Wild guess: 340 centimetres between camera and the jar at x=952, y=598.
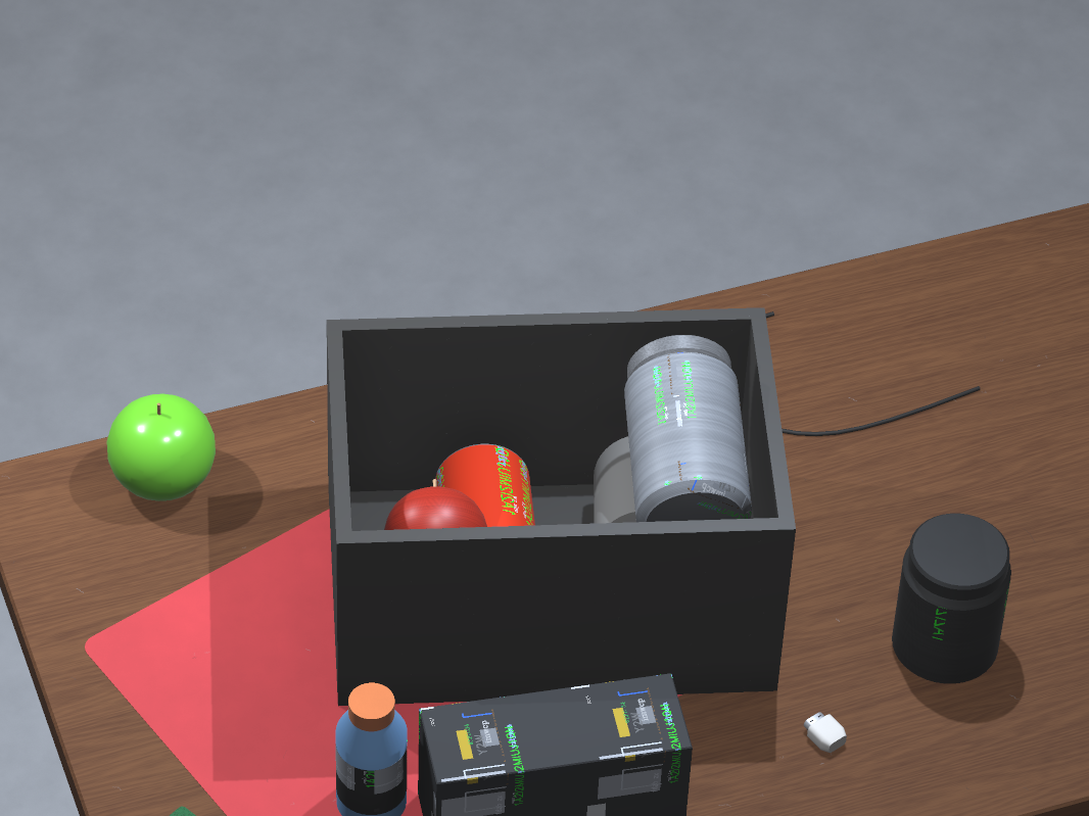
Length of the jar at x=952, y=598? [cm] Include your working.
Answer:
Depth ≈ 285.0 cm
Edges: (940, 682), (965, 514)
Size in the image = √((965 − 940)² + (682 − 514)²) = 170 px
Focal length ≈ 4200 px
Physical size = depth × size in the image / focal length = 285.0 × 170 / 4200 = 11.5 cm
